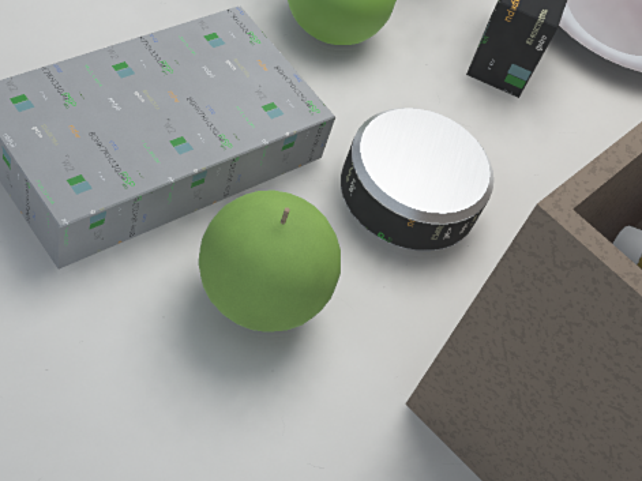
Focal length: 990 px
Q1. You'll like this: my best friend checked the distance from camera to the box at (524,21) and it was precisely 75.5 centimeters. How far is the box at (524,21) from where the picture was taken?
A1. 75.5 centimeters

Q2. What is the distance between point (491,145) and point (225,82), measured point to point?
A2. ~21.9 centimeters

